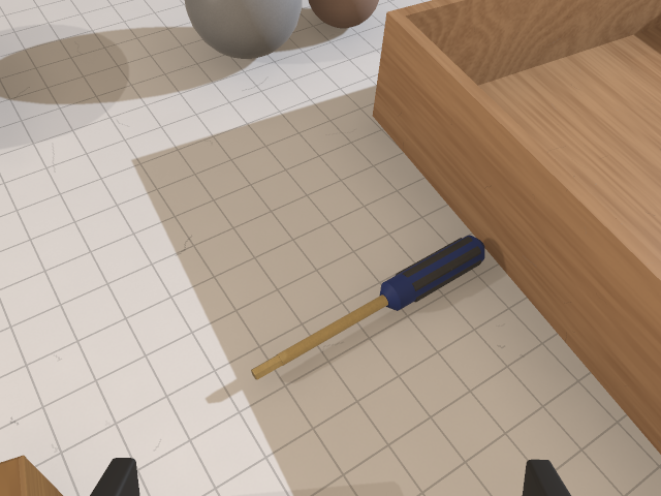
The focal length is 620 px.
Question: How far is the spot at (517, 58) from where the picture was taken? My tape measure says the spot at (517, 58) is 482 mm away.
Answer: 482 mm

